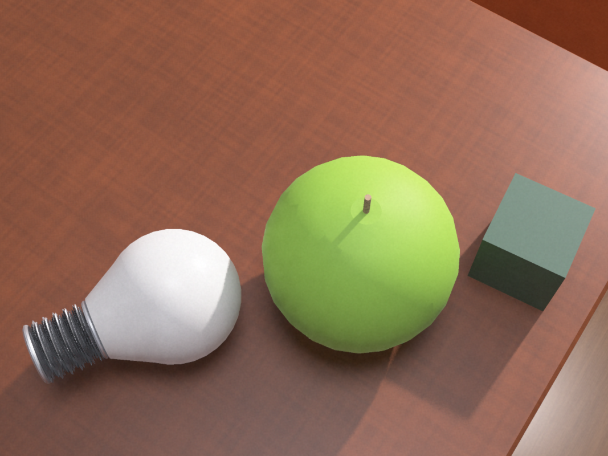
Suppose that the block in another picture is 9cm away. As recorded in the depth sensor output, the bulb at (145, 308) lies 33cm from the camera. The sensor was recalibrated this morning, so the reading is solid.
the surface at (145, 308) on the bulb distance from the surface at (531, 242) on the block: 16cm
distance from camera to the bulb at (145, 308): 33cm
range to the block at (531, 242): 36cm
